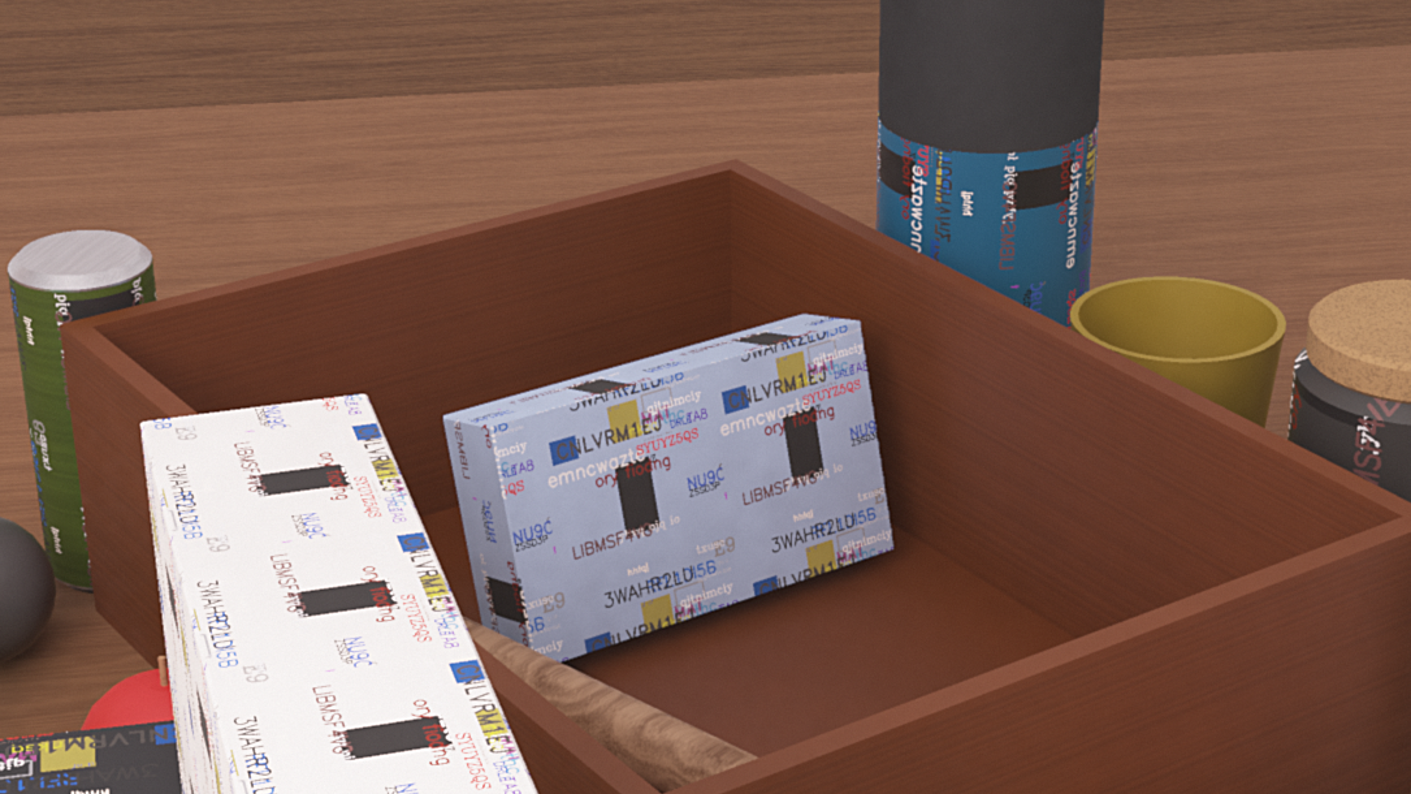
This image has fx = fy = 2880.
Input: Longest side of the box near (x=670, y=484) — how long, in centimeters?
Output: Around 17 cm, longest side.
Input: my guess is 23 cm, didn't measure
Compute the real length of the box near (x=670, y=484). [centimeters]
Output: Looks like 17 cm.
